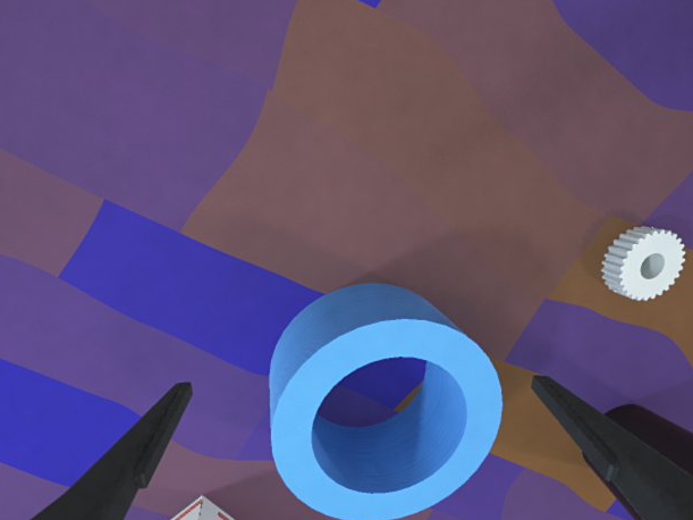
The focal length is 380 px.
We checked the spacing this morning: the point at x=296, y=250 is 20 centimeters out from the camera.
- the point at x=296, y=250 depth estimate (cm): 20
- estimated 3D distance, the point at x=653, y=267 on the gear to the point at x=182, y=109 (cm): 28.3
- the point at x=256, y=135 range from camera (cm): 18.1
